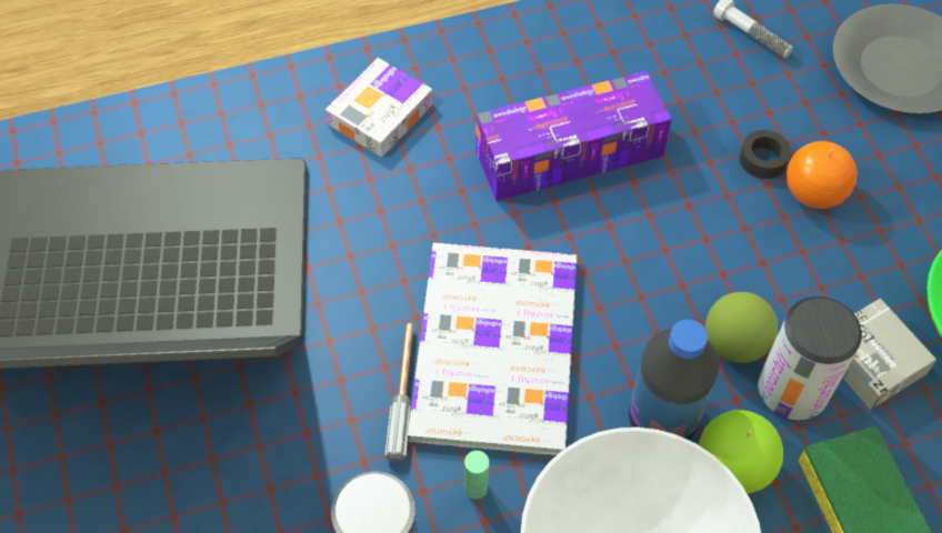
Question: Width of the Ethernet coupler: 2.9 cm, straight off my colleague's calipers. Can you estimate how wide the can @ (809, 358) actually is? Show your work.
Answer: Distance from the camera ~ 107.2 cm
Endpoints: (774, 341), (842, 375)
Size in pixels = sqrt((842 - 774)**2 + (375 - 341)**2) = 76 px
Focal length ~ 1240 px
Physical size = distance from the camera * size in pixels / focal length = 107.2 * 76 / 1240 = 6.6 cm
